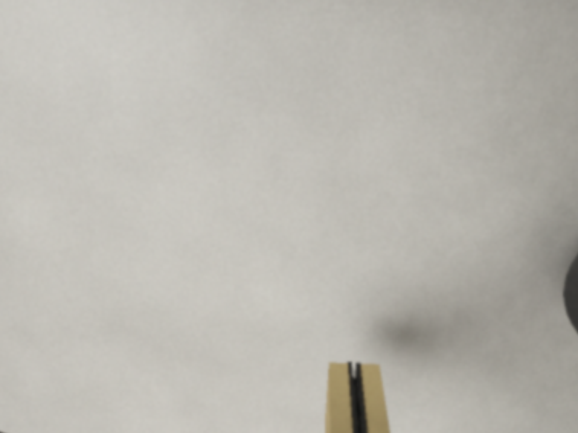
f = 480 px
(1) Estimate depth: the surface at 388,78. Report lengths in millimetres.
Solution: About 94 mm
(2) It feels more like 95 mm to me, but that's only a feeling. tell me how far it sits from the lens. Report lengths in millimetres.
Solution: About 94 mm
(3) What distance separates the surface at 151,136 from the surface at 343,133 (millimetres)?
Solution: About 40 mm
